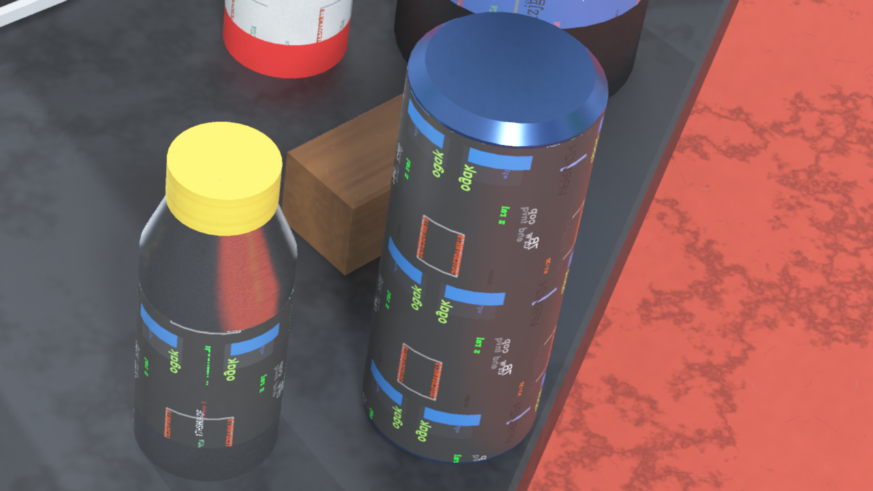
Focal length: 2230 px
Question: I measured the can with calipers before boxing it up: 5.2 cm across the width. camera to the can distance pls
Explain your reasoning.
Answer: Real size ≈ 5.2 cm (from the question)
Edges: (386, 218), (571, 257)
Size in the image = sqrt((571 - 386)^2 + (257 - 218)^2) = 189 px
Depth = focal length * real size / size in the image = 2230 * 5.2 / 189 = 61.4 cm
